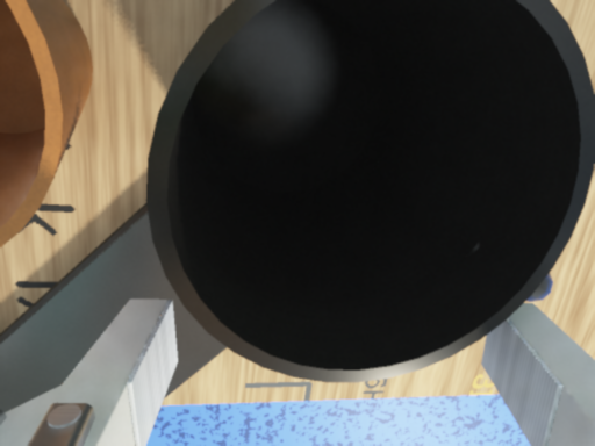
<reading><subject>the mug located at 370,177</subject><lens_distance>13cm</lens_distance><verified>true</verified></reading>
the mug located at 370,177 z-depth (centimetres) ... 13
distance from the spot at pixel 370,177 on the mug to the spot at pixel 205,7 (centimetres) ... 6.4
